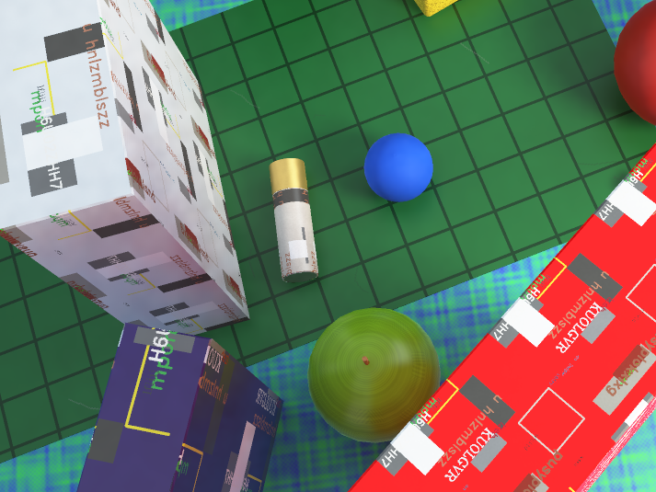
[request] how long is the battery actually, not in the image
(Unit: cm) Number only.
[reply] 7.3
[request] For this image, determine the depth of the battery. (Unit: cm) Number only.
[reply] 65.9
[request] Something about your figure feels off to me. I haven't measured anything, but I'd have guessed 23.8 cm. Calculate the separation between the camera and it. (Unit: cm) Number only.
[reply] 65.9
